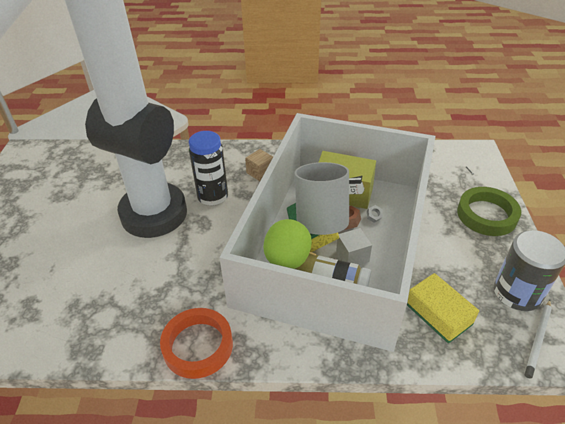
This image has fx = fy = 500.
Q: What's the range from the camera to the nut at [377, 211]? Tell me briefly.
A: Roughly 90.5 centimetres from the viewpoint.
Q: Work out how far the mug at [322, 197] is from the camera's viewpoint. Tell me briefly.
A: I'd say 73 centimetres.
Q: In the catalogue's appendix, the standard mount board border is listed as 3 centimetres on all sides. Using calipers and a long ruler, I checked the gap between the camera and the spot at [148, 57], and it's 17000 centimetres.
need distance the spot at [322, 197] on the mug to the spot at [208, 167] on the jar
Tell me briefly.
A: Somewhere around 24.4 centimetres.
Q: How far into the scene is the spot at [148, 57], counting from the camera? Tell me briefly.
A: 17000 centimetres can't be right. It looks like about 293.7 centimetres.
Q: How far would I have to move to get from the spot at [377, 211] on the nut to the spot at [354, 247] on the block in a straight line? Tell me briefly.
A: I'd say 12.9 centimetres.
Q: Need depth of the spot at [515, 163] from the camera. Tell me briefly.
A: Approximately 217.9 centimetres.
